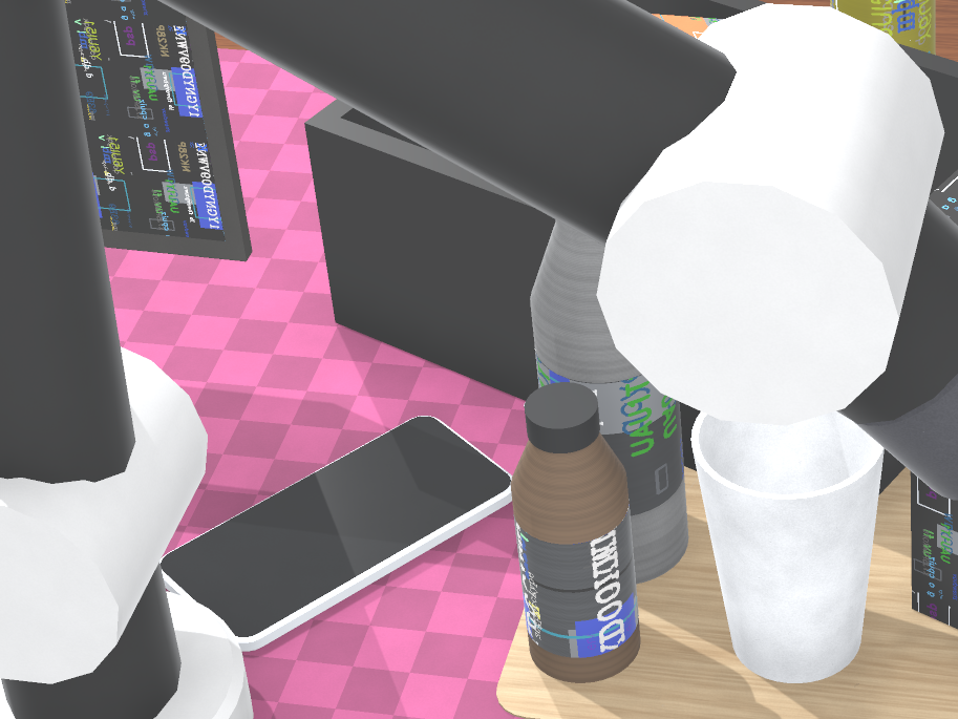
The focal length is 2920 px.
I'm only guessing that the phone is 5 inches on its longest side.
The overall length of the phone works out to 6 inches.
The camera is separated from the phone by 52 inches.
